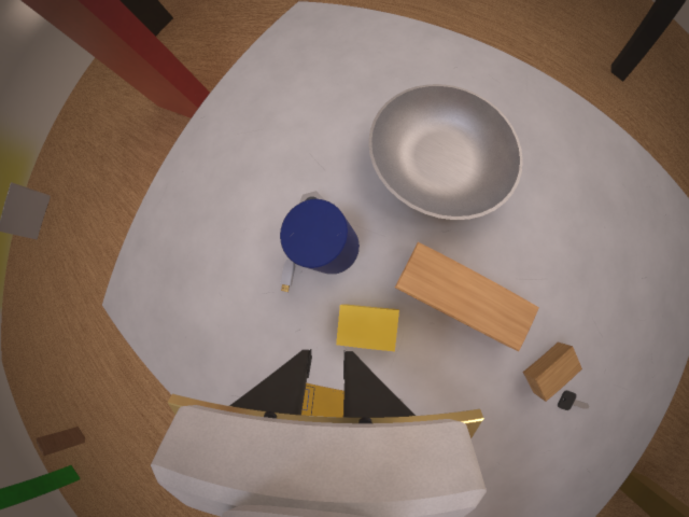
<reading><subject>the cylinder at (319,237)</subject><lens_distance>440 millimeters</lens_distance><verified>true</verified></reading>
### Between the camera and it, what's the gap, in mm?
440 millimeters

